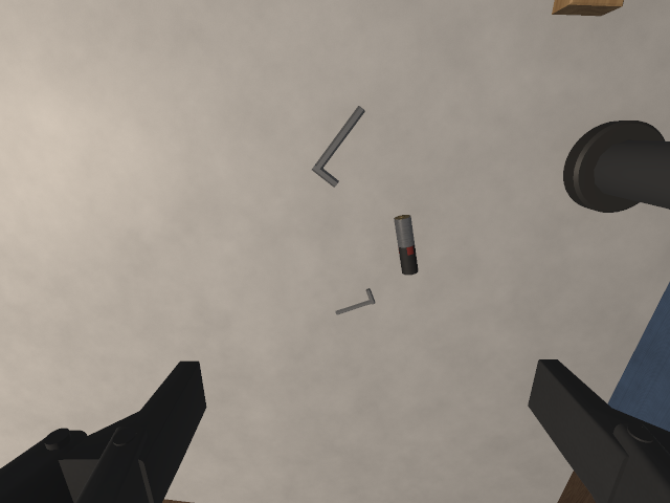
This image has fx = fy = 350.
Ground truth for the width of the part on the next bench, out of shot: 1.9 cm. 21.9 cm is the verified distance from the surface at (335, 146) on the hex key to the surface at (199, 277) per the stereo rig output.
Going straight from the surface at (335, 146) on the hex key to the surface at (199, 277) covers 21.9 cm.
